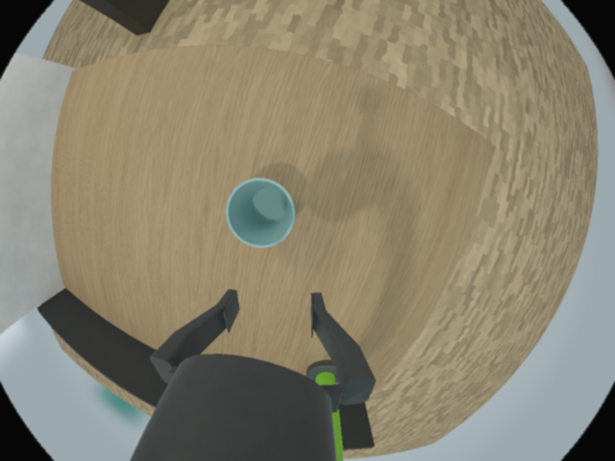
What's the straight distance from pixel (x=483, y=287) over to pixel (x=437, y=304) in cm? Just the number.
49.5
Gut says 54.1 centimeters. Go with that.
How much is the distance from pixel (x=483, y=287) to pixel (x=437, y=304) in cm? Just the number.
49.5
